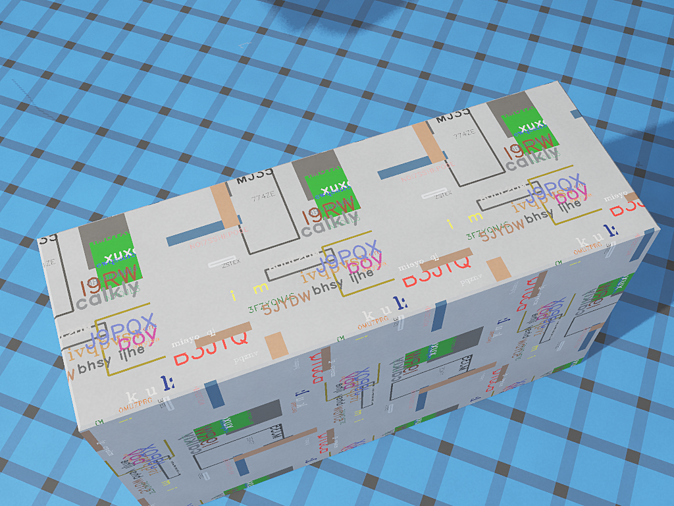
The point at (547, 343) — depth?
27.4 centimetres

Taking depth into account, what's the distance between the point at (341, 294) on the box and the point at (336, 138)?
16 centimetres

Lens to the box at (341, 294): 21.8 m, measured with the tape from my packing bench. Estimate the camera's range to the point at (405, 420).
28.7 centimetres

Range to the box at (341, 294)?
I think there's been a mix-up: it looks like 21.8 centimetres, not 21.8 m.

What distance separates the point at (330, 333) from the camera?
21.2 centimetres

